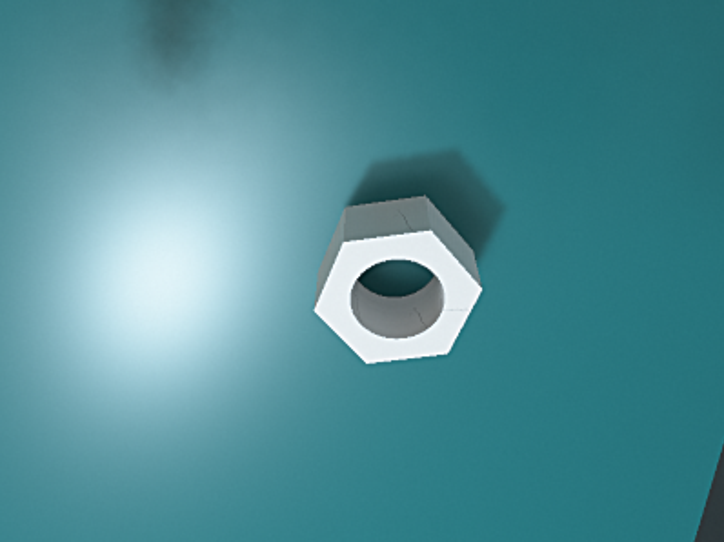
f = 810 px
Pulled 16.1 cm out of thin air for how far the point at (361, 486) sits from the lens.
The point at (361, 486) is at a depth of 18.4 cm.
